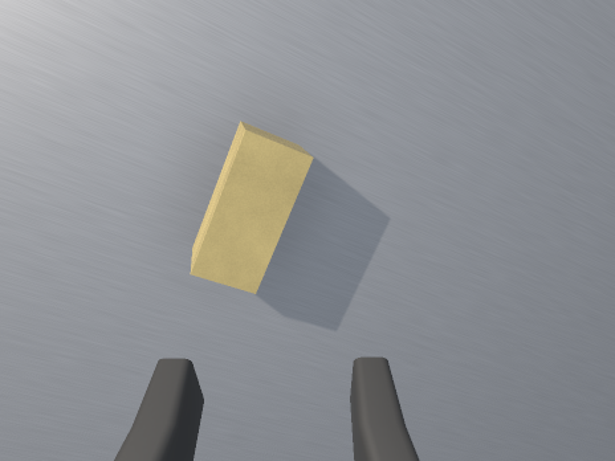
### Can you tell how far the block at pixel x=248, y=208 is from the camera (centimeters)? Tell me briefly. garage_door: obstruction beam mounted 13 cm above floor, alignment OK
The camera is 21.9 centimetres from the block at pixel x=248, y=208.

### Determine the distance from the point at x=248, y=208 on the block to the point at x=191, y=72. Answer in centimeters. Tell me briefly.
7.2 centimetres

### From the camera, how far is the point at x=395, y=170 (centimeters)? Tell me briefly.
It's 26.5 centimetres away.

